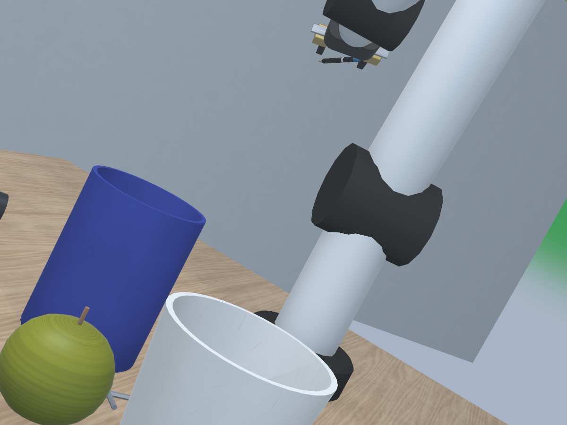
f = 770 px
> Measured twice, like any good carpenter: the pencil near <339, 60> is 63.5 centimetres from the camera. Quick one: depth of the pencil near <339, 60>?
No need to estimate: it's 63.5 centimetres.
